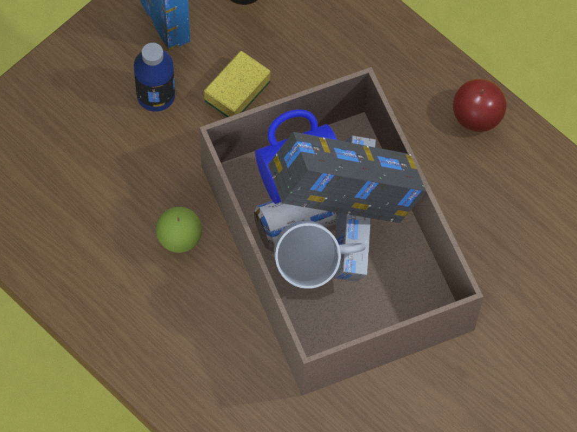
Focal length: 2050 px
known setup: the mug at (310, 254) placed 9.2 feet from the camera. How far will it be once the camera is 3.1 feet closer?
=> 6.1 feet
